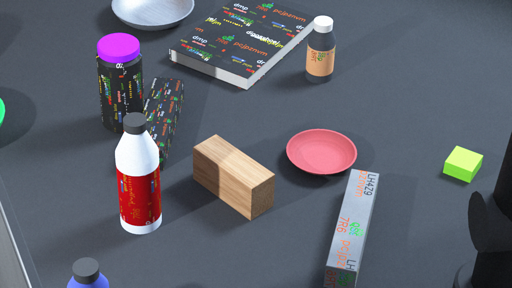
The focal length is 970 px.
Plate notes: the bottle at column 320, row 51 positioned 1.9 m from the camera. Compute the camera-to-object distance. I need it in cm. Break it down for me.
Depth = 190.0 cm (as stated)
There's nothing to calculate: the depth is 190.0 cm.
